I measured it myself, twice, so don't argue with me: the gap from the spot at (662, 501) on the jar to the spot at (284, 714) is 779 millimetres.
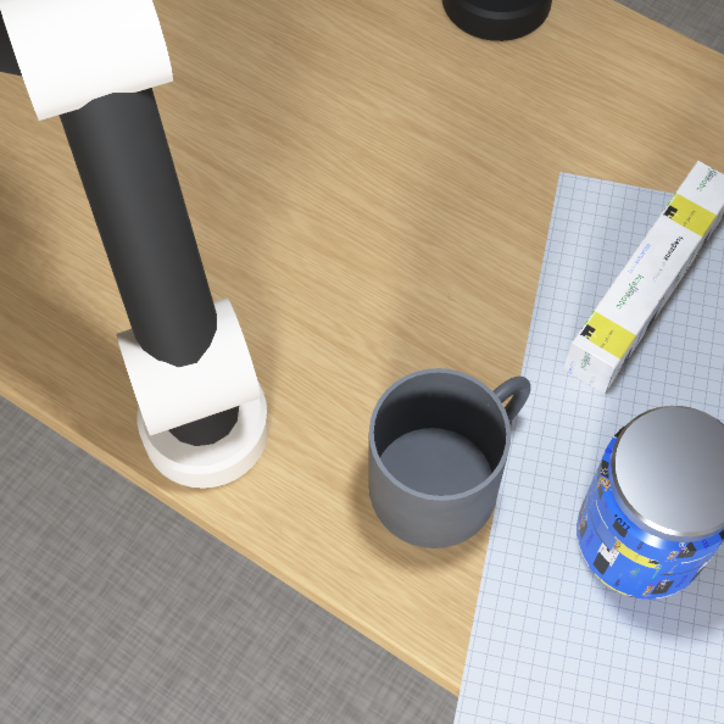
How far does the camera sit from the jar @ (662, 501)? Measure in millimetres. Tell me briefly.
720 millimetres.

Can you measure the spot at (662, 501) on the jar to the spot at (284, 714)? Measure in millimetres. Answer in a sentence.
That's given as 779 millimetres.

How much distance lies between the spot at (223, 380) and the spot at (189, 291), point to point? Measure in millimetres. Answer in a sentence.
I get 60 millimetres.

